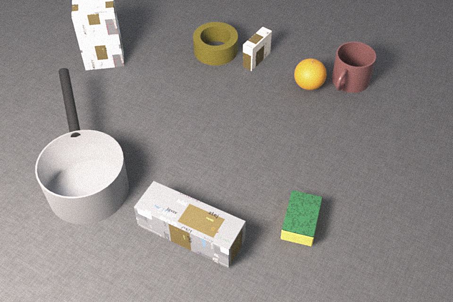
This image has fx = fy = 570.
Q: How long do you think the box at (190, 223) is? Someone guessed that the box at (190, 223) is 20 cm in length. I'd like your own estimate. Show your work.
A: Distance from the camera ≈ 108.3 cm
Opposite edges: (139, 199), (240, 246)
Size in pixels = sqrt((240 - 139)^2 + (246 - 199)^2) = 111 px
True size = distance from the camera * size in pixels / focal length = 108.3 * 111 / 570 = 21.1 cm
